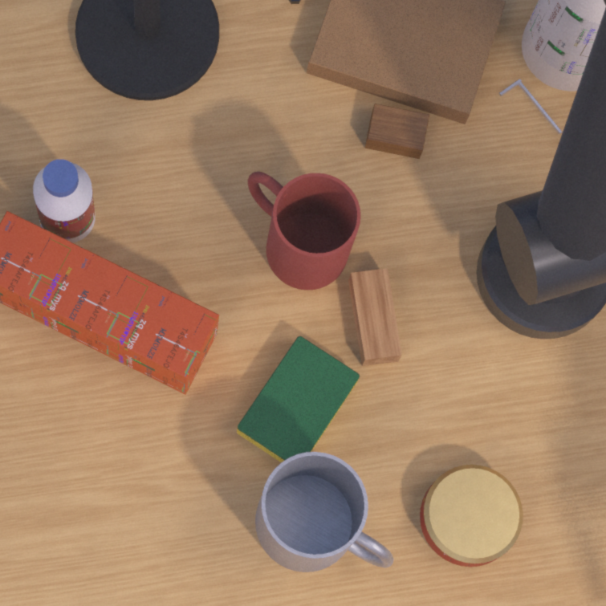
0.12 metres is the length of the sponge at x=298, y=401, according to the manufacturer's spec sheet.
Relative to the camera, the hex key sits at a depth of 1.98 metres.
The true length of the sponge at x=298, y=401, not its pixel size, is 0.12 metres.
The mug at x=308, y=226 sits 1.94 metres from the camera.
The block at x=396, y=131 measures 0.06 metres across.
